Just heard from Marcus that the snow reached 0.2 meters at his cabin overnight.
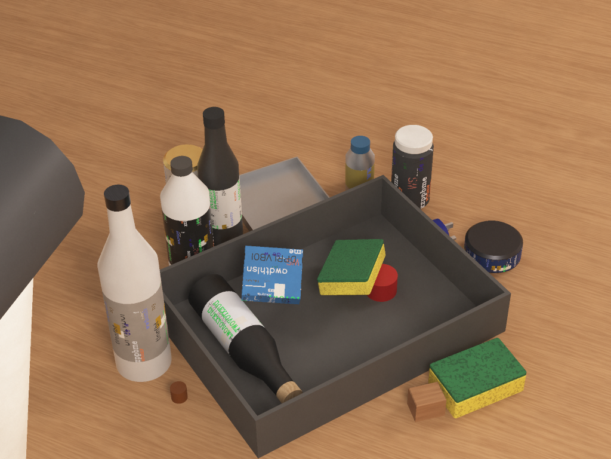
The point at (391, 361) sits 1.5 meters from the camera.
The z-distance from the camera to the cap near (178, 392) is 1.5 meters.
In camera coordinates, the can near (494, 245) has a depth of 1.7 meters.
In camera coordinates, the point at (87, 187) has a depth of 1.8 meters.
